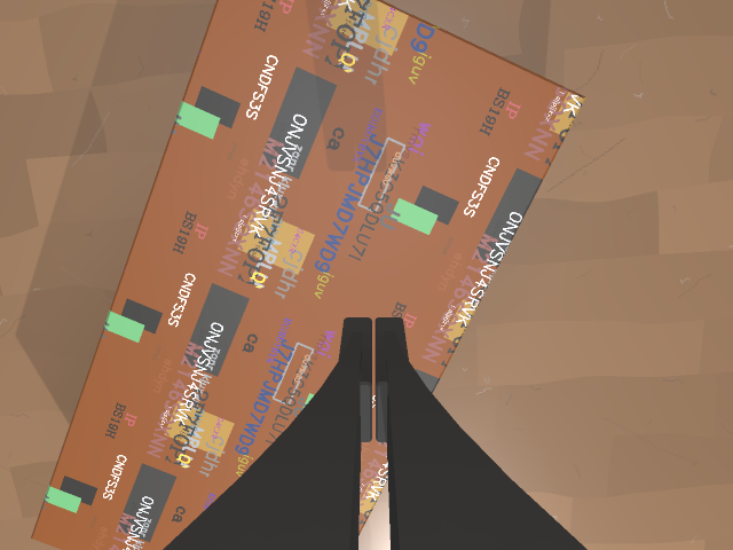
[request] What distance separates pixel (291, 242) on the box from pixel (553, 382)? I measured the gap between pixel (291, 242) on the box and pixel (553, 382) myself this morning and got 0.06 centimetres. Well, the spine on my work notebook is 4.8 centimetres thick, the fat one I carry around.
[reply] It looks closer to 13.1 centimetres, so I'd double-check that 0.06 centimetres.
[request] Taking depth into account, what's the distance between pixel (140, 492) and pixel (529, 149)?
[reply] approx 17.4 centimetres
